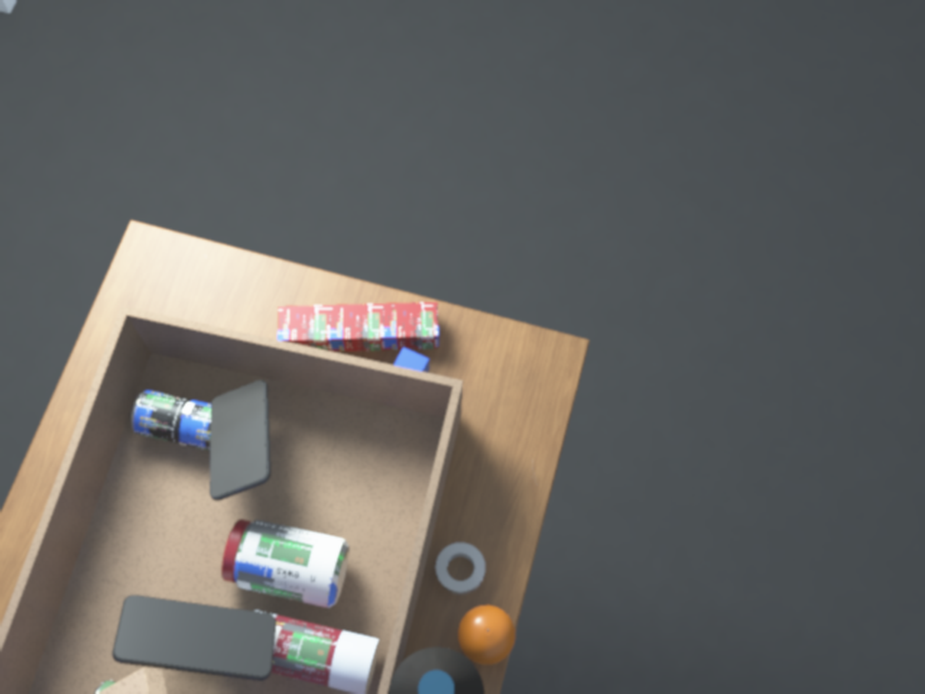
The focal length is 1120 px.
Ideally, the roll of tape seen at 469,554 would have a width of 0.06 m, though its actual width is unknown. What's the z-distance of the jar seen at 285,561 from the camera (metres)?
About 1.21 m
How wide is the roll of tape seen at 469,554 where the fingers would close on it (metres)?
About 0.05 m
